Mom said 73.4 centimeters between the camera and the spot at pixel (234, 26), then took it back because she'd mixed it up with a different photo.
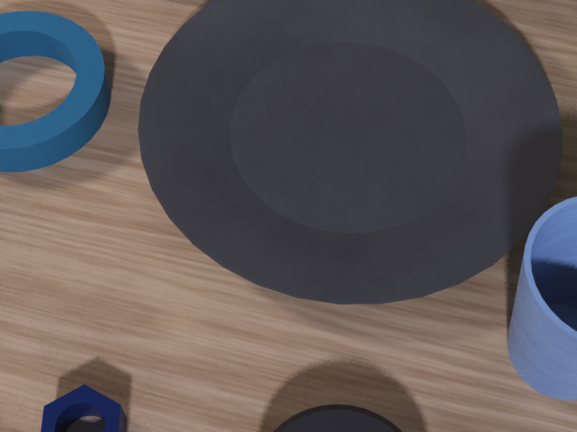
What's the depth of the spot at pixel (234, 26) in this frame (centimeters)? 58.7 centimeters
